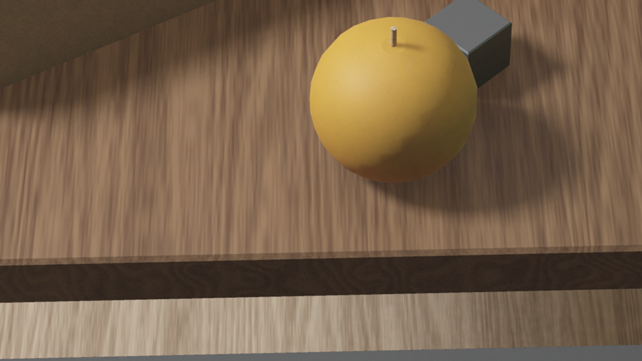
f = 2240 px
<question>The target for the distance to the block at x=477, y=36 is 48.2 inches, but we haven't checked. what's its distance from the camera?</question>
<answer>around 39.9 inches</answer>
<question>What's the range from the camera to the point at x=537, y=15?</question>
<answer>around 41.8 inches</answer>
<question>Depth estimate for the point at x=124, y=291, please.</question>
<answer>around 38.8 inches</answer>
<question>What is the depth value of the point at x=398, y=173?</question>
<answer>around 38 inches</answer>
